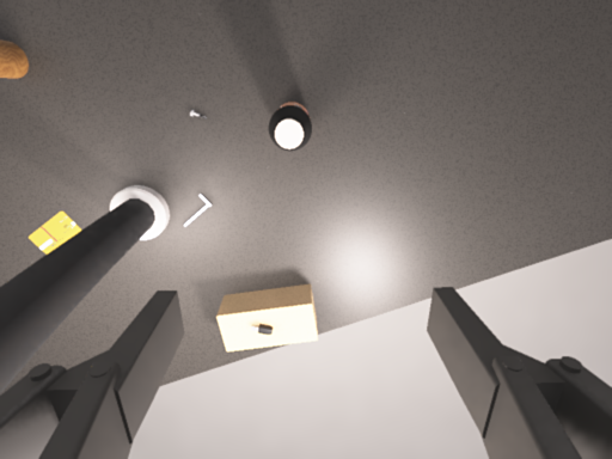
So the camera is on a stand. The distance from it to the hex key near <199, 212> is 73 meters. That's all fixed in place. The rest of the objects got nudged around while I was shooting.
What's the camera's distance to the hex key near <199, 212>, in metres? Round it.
That 73 meters doesn't fit this picture. I'd estimate 0.58 meters.
